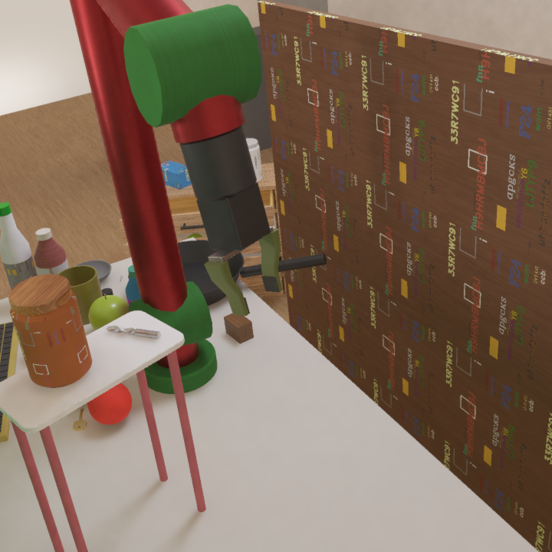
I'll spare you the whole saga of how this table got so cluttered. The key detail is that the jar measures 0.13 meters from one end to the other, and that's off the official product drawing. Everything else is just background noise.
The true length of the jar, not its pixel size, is 0.13 meters.
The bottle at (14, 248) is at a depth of 1.55 meters.
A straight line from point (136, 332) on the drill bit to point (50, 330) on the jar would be 0.14 meters long.
